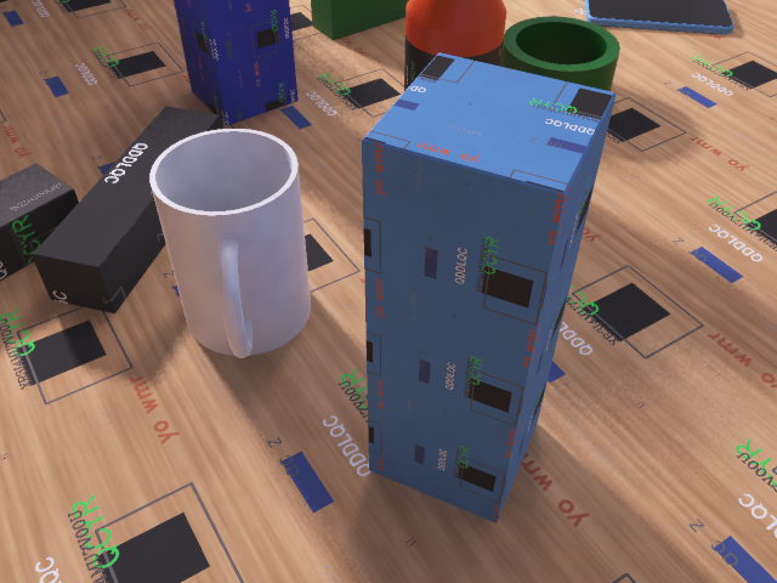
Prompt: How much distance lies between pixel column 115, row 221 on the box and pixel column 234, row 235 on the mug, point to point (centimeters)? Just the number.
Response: 13.3

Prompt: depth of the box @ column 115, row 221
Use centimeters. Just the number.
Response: 49.2

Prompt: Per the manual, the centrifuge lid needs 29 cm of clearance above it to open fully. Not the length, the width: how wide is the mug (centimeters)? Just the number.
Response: 7.6

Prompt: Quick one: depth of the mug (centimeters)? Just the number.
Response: 40

